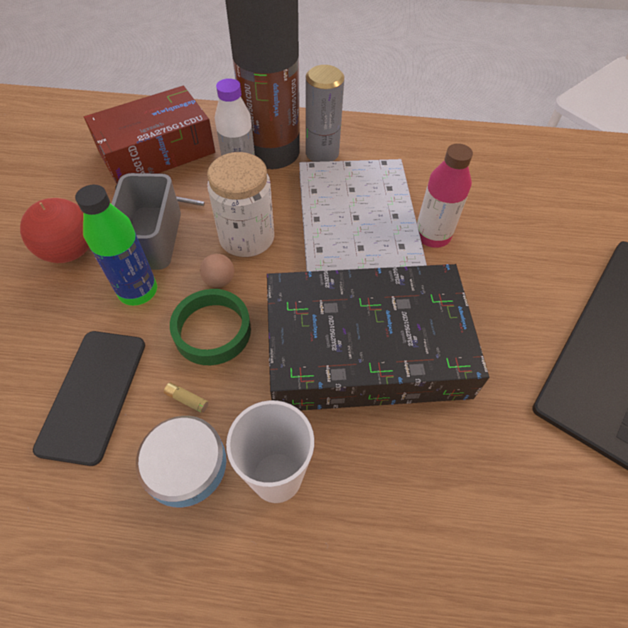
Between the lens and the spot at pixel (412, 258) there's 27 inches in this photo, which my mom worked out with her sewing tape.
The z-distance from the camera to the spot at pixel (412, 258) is 27 inches.
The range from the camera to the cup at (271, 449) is 21.2 inches.
